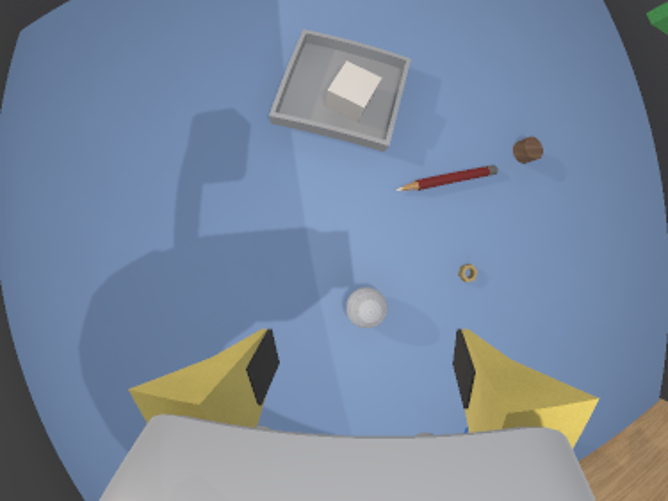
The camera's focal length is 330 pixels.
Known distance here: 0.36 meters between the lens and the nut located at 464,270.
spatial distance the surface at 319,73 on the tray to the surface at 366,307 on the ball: 0.273 meters
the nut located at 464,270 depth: 0.36 meters
